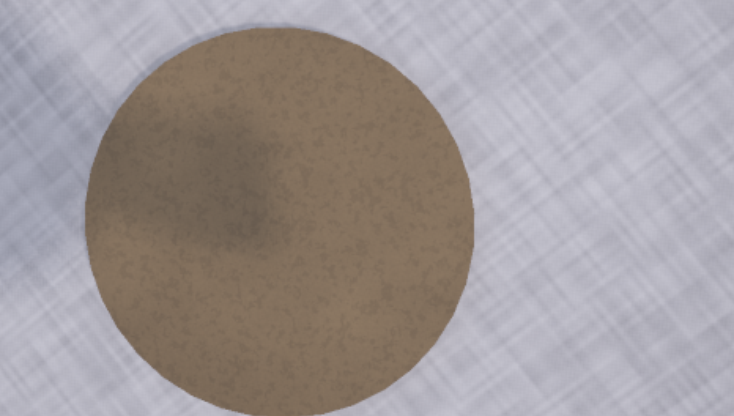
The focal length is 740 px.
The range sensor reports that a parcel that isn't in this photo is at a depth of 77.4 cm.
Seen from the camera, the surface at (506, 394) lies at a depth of 20 cm.
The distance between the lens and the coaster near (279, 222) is 19.1 cm.
